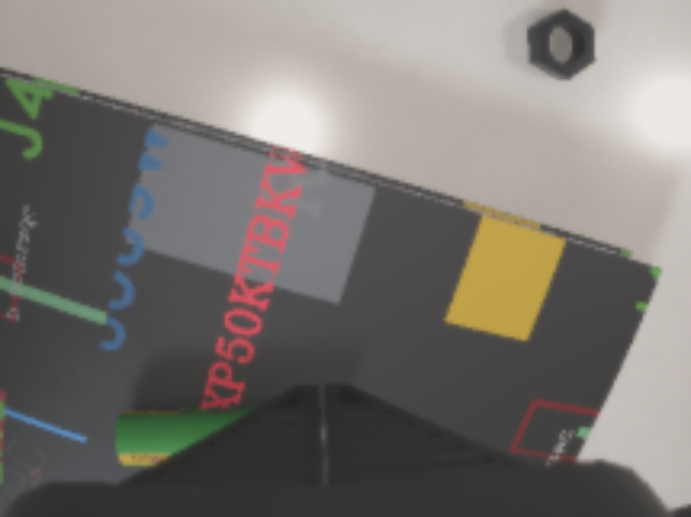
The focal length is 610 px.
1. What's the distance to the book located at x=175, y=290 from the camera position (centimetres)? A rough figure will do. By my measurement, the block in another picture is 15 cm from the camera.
14 cm
